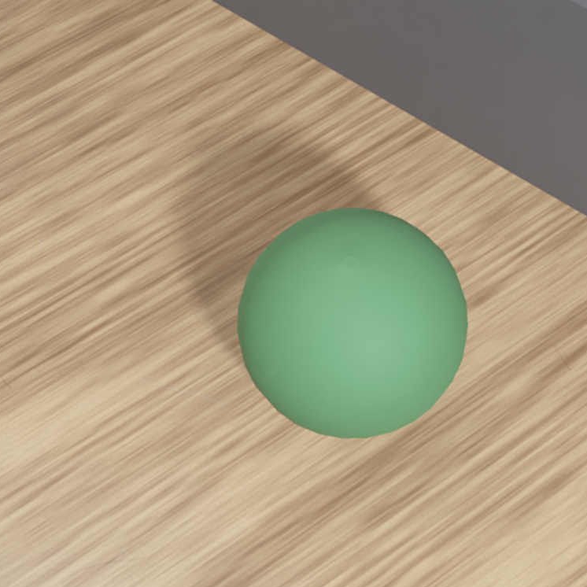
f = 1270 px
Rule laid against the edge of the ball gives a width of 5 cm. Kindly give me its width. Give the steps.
Actual size ≈ 5.0 cm, as given
So the width is 5.0 cm.
